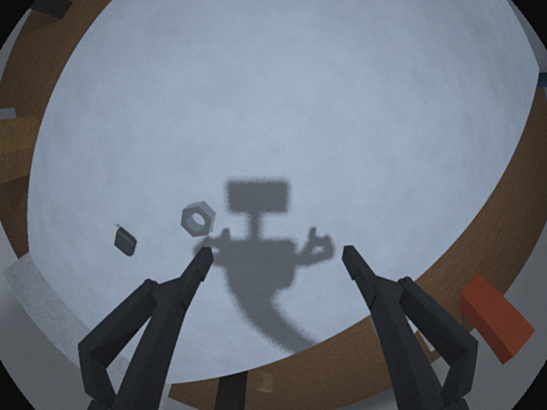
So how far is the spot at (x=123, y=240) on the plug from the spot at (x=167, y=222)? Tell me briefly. Approximately 79 mm.
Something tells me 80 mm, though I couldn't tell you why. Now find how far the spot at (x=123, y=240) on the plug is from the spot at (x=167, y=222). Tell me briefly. Approximately 79 mm.
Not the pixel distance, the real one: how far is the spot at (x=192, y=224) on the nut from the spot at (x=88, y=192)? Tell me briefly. 185 mm or so.
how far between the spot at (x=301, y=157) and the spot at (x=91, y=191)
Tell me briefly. Roughly 288 mm in a straight line.
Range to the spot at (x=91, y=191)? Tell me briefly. 192 mm from the camera.
